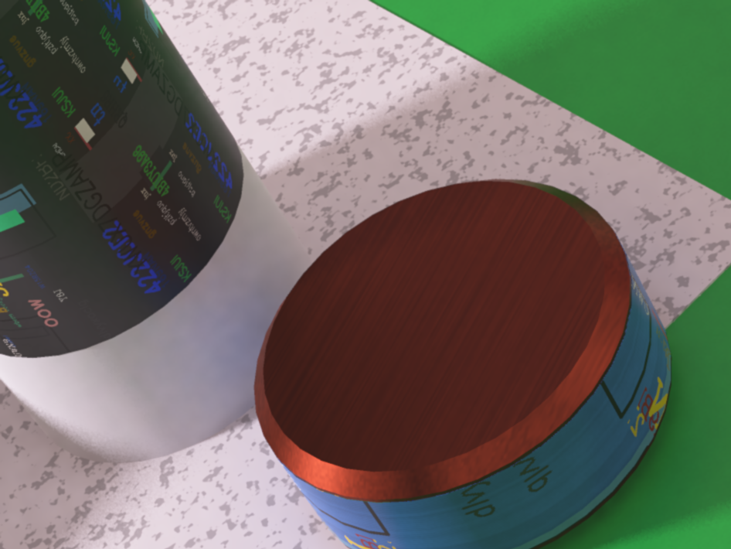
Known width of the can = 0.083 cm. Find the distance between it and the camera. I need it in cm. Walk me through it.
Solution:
0.083 cm can't be right, so I'll go by the picture.
Real size ~ 8.3 cm
Edges: (298, 487), (632, 265)
Size in pixels = sqrt((632 - 298)**2 + (487 - 265)**2) = 401 px
Focal length ~ 2690 px
Distance = focal length * real size / size in pixels = 2690 * 8.3 / 401 = 55.7 cm
